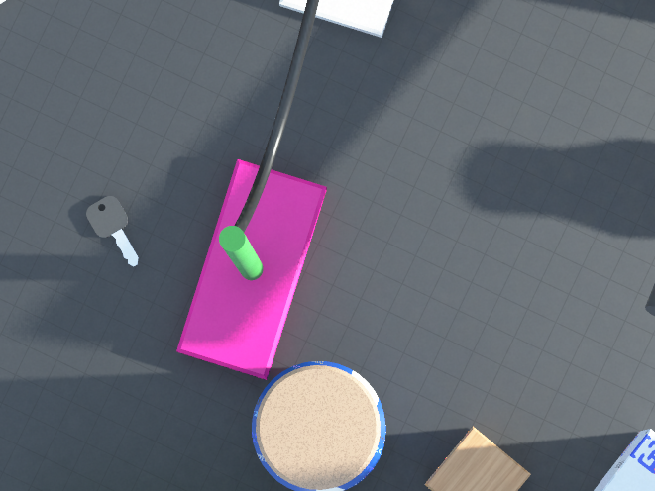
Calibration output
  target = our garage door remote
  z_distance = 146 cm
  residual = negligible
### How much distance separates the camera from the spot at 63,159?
212 cm

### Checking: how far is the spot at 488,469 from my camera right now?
206 cm

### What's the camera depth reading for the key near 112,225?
211 cm

